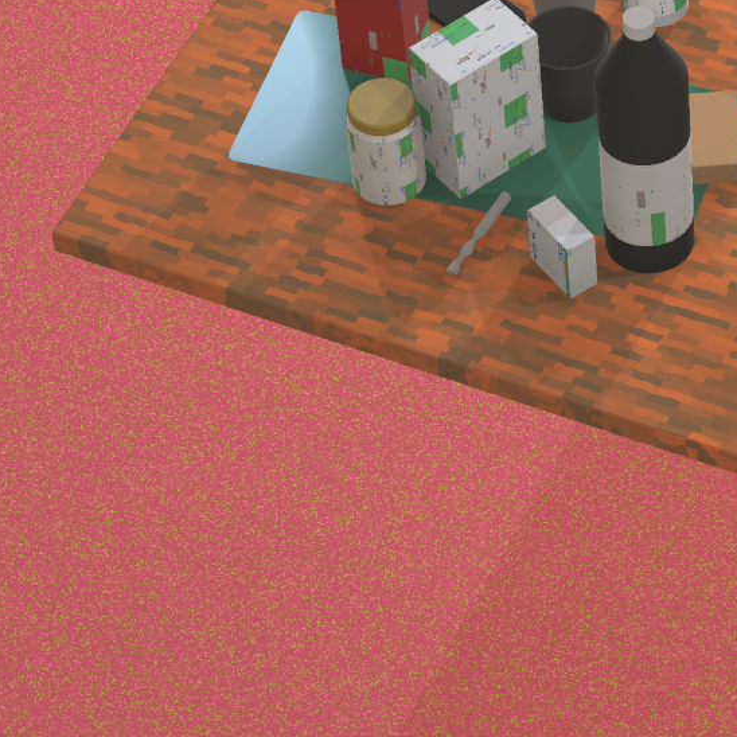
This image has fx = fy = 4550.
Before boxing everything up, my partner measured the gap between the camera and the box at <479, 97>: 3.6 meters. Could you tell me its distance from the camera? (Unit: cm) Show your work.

Depth = 360.0 cm (from the question)
So the depth is 360.0 cm.
